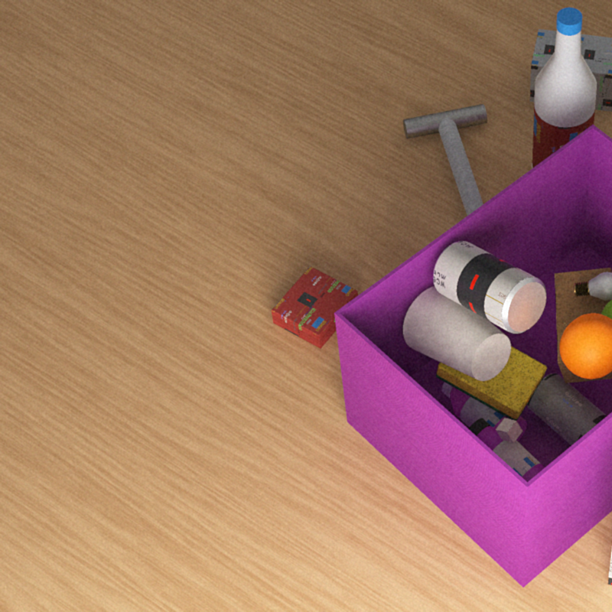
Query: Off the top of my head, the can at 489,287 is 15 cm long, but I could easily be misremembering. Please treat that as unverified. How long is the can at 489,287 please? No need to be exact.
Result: Around 13 cm long.
